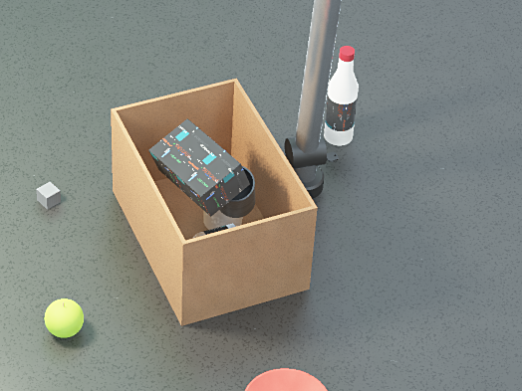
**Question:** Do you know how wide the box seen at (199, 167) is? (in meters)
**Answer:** 0.11

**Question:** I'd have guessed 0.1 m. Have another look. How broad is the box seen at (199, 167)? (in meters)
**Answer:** 0.11

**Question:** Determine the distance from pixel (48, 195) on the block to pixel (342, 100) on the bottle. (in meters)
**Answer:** 0.62

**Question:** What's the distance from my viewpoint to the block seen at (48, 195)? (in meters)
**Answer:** 3.31

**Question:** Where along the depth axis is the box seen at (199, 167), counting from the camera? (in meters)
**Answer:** 3.11

